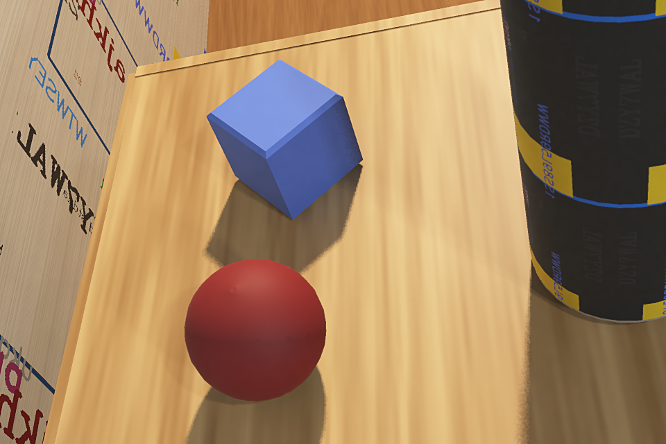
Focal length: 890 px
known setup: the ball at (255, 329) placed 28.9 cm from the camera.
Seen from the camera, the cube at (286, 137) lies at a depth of 34.8 cm.
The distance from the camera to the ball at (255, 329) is 28.9 cm.
